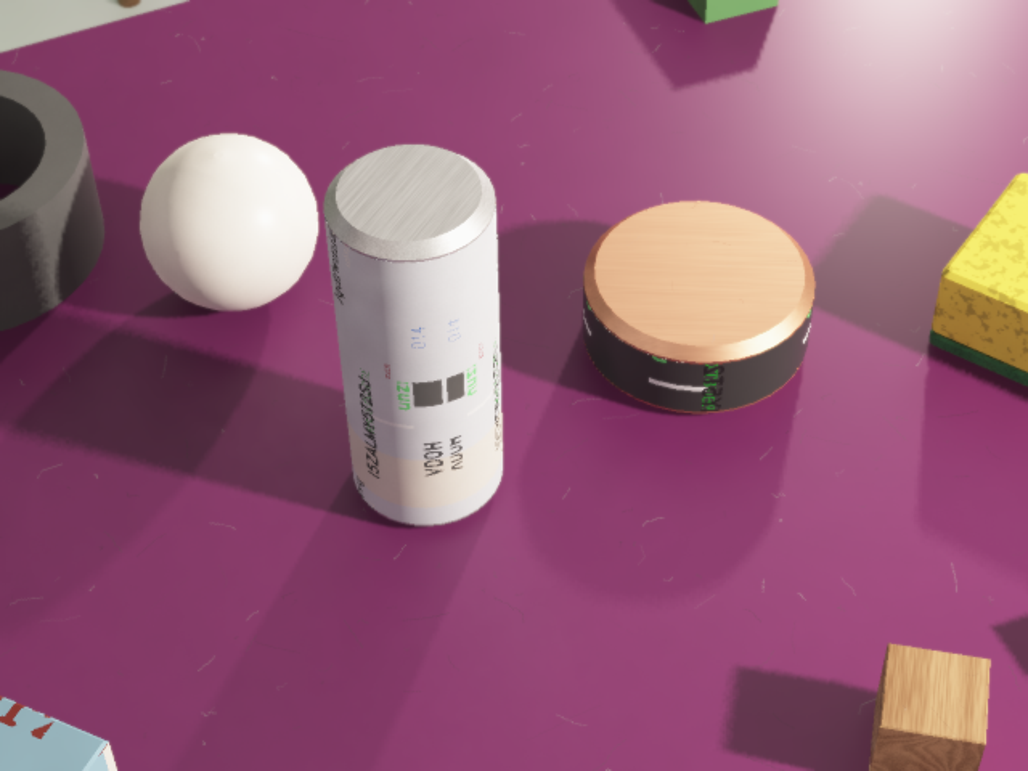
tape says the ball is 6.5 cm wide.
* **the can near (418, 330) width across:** 5.1 cm
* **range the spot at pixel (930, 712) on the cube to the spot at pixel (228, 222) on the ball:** 30 cm
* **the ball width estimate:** 6.5 cm
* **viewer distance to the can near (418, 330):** 60.4 cm
